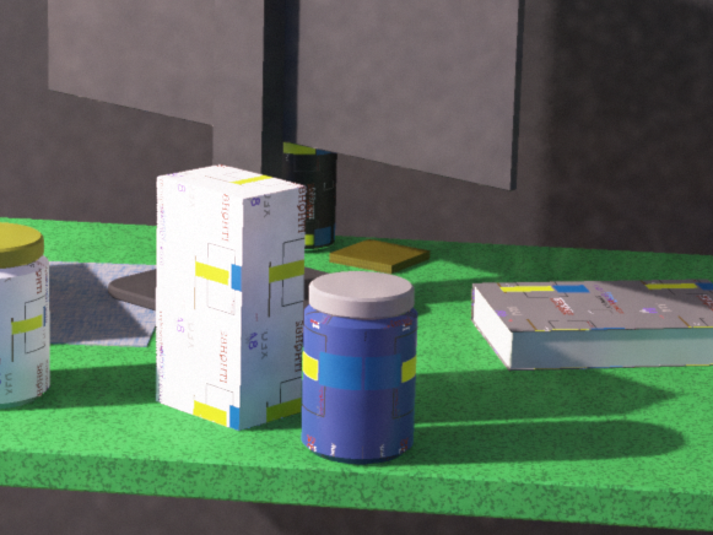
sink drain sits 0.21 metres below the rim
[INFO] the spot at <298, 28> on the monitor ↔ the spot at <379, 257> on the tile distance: 0.3 metres.
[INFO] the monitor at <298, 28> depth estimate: 1.9 metres.
